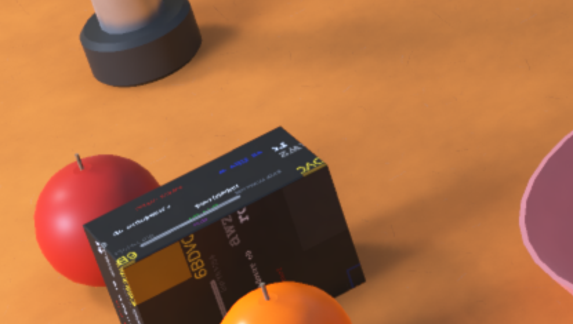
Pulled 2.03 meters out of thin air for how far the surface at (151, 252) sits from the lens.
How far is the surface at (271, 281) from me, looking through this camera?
1.46 meters

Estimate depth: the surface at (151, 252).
1.42 meters

